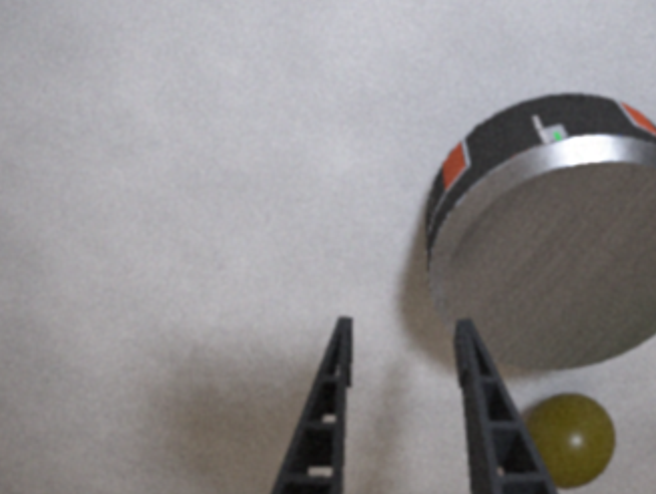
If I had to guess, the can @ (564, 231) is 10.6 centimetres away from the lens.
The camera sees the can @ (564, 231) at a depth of 13 centimetres.
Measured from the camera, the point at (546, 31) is 13.2 centimetres away.
